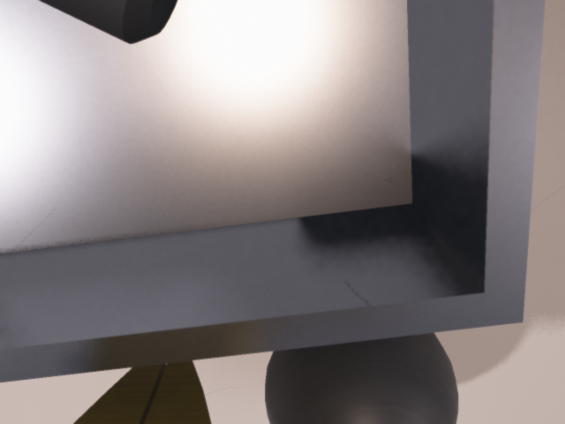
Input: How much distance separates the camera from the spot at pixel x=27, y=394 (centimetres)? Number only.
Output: 12.4
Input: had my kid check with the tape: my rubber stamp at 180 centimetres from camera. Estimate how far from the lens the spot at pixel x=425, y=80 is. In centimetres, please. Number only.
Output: 8.4
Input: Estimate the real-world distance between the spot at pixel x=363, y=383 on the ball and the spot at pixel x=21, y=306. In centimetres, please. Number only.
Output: 6.1
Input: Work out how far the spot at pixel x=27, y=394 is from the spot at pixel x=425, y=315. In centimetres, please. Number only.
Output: 10.8
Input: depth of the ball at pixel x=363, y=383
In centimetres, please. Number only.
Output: 8.3
